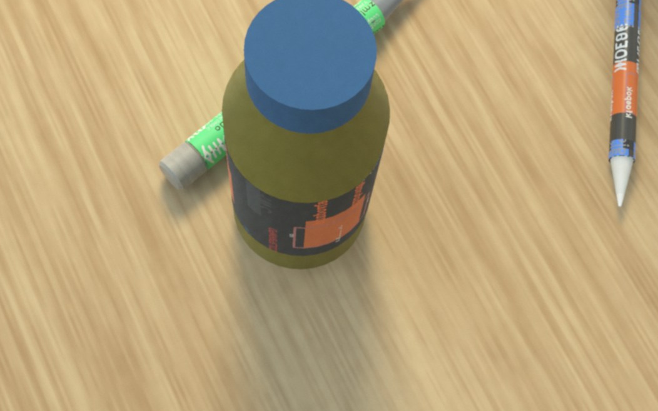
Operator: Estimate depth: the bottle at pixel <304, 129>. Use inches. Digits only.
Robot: 9
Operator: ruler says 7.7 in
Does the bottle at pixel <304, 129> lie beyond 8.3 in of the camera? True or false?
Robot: False.
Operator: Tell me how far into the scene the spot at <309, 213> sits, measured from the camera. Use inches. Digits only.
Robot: 8.9
